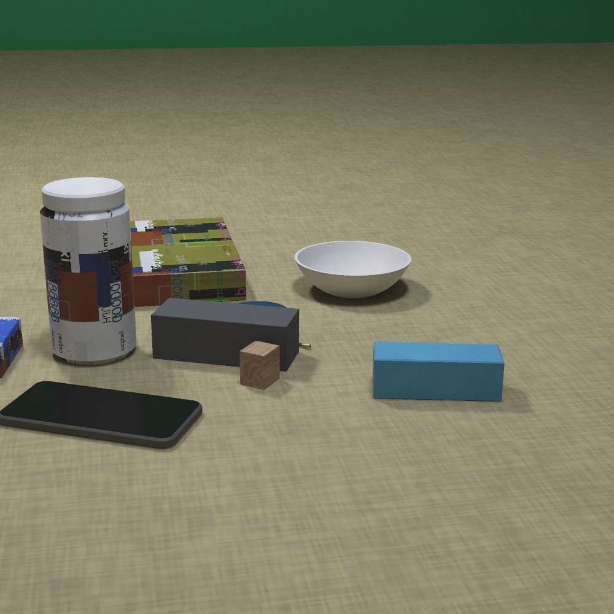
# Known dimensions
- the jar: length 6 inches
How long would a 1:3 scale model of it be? 2 inches.
